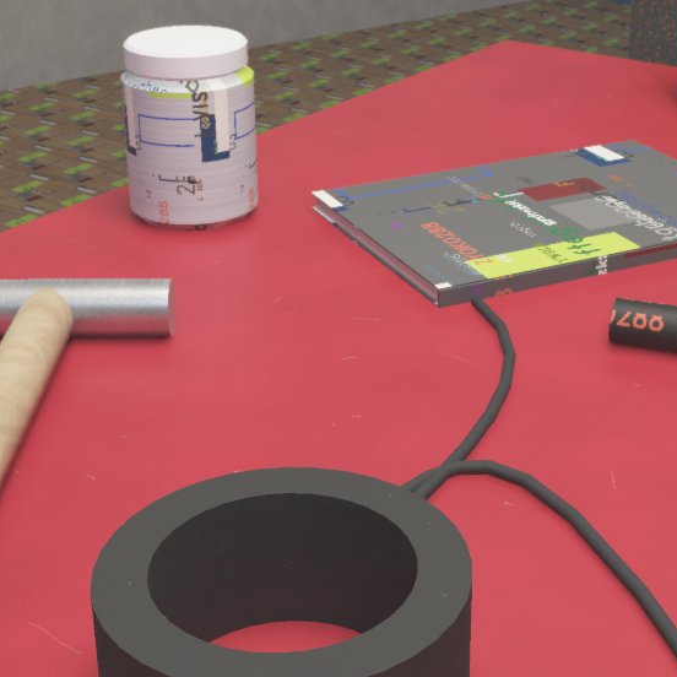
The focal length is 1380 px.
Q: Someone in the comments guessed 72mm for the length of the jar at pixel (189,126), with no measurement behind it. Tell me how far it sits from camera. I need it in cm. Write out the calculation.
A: Physical size ≈ 11.2 cm
Opposite edges: (184, 26), (193, 229)
Apparent size = √((193 − 184)² + (229 − 26)²) = 203 px
Depth = focal length × physical size ÷ apparent size = 1380 × 11.2 ÷ 203 = 76.1 cm
